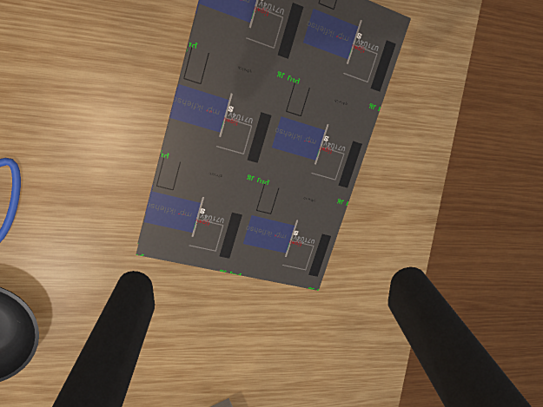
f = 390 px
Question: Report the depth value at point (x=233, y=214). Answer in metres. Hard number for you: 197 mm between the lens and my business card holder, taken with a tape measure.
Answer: roughly 0.316 m

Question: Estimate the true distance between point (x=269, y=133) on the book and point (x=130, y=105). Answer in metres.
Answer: roughly 0.113 m

